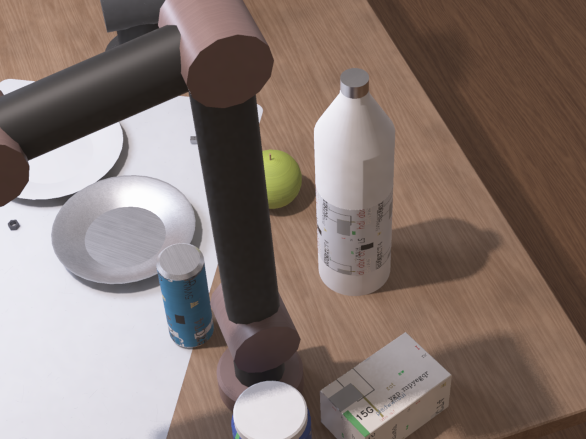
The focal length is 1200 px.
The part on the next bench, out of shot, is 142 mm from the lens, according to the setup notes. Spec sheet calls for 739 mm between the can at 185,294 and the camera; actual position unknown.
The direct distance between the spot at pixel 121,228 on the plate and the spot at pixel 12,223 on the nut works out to 143 mm.
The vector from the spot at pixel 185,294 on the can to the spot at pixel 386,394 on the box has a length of 246 mm.
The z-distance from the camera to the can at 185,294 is 1328 mm.
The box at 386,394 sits 1280 mm from the camera.
